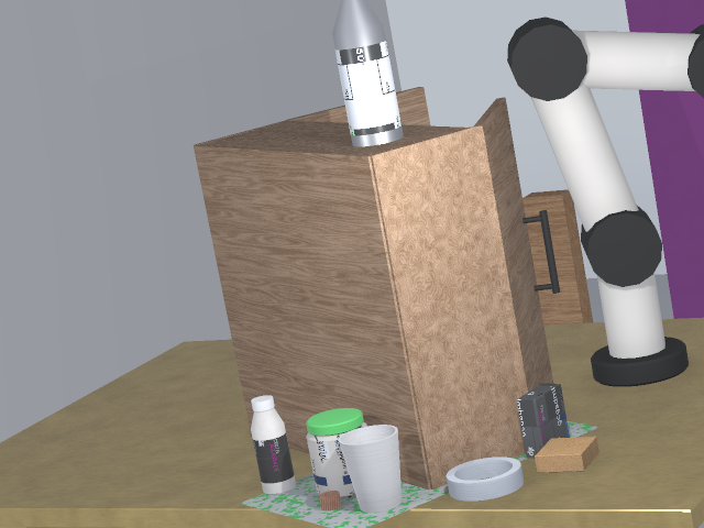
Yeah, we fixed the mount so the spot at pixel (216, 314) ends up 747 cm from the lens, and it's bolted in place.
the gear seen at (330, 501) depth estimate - 302 cm
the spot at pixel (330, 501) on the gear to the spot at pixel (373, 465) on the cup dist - 11 cm
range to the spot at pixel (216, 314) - 747 cm
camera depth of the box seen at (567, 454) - 299 cm
